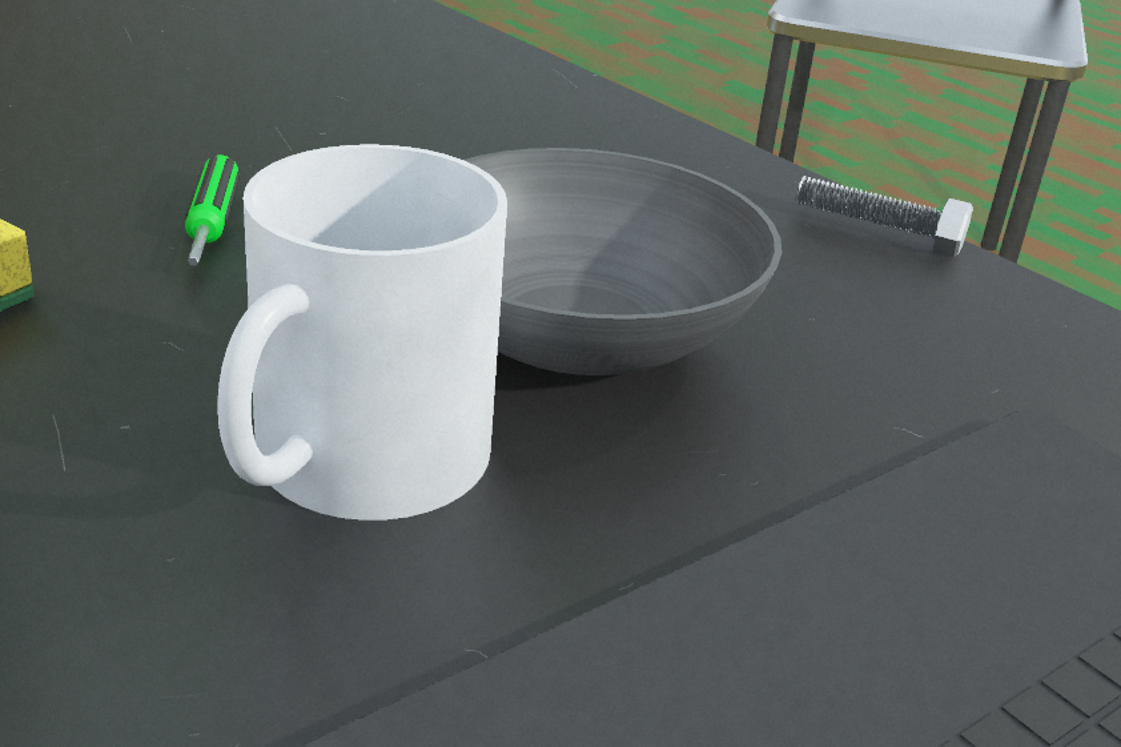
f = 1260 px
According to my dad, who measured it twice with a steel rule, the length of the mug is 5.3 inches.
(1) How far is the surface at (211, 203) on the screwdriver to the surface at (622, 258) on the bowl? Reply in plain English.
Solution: 7.9 inches
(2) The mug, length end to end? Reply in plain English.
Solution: It's 5.3 inches long.
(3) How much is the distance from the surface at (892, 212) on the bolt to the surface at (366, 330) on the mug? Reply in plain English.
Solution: 14.1 inches
